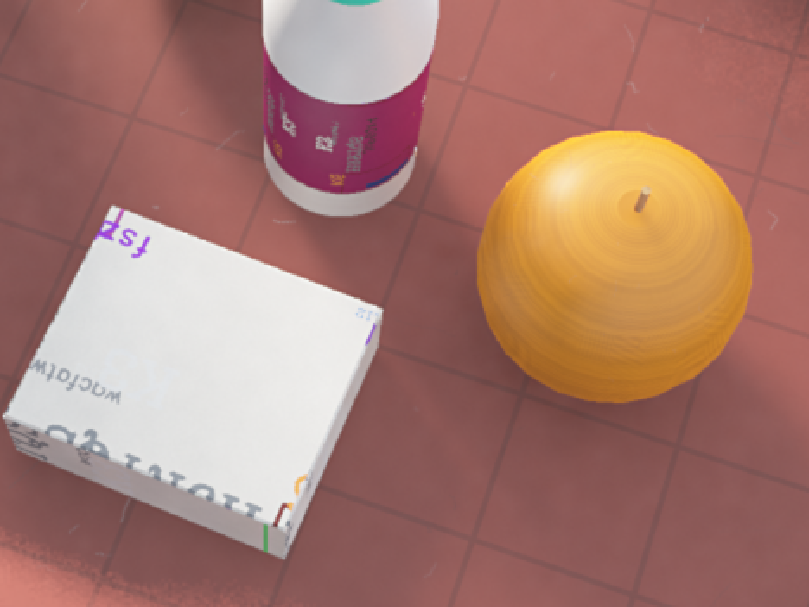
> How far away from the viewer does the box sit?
482 mm.
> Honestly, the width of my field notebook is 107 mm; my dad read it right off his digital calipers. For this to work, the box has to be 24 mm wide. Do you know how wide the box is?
90 mm.
